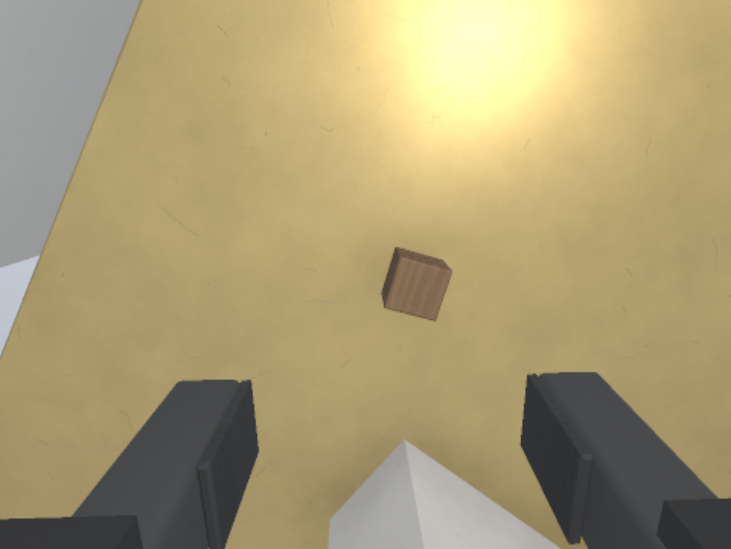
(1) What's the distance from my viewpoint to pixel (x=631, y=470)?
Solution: 64 mm
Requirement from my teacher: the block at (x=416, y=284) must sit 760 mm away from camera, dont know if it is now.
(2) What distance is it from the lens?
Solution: 230 mm
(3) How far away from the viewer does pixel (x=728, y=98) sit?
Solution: 237 mm
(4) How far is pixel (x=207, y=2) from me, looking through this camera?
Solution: 220 mm
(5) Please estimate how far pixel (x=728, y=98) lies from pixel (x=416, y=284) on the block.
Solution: 200 mm
